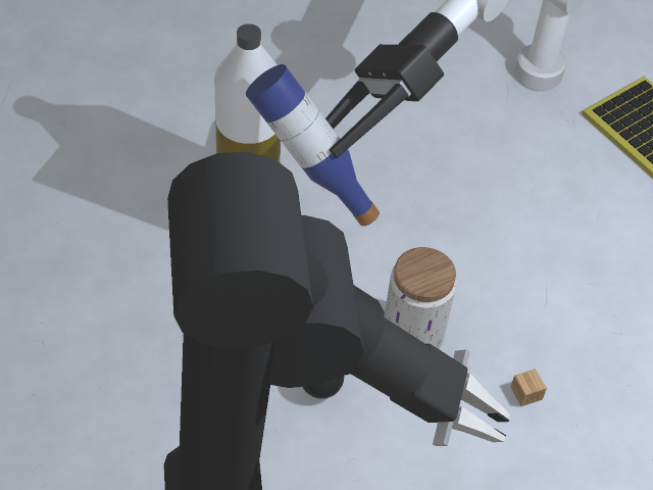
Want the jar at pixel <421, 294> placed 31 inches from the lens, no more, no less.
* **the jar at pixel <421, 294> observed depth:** 59.5 inches
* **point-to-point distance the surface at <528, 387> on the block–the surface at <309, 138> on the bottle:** 16.5 inches
